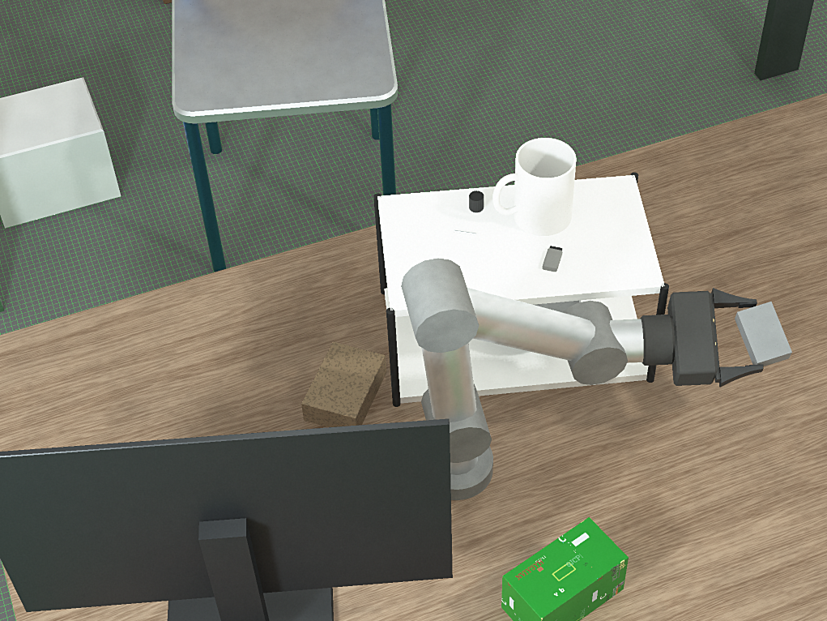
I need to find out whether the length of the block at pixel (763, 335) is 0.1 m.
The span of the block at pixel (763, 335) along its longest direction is 0.08 m.
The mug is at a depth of 2.02 m.
